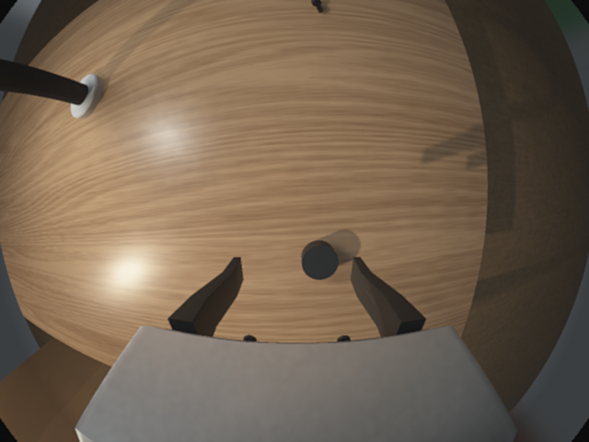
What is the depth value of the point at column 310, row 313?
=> 30.7cm
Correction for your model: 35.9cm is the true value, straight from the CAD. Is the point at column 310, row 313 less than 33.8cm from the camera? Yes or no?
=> no
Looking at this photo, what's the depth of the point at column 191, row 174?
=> 31.9cm
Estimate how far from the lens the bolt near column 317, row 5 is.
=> 25.2cm
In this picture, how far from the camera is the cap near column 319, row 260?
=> 31.2cm
